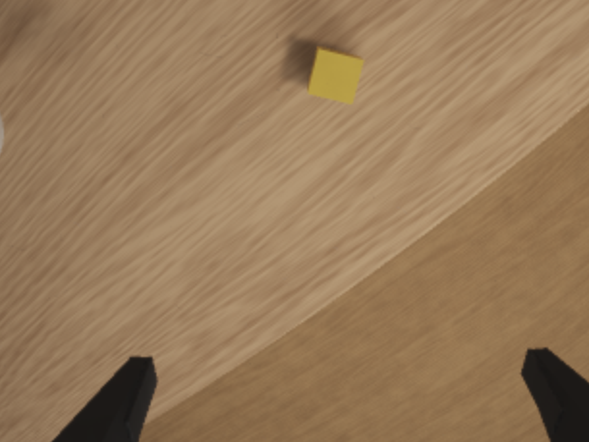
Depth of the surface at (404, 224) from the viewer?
approx. 46.2cm
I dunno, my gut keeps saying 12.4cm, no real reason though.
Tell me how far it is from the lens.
approx. 46.2cm
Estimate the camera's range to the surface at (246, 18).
approx. 39.3cm
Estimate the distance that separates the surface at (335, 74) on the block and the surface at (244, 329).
approx. 26.9cm
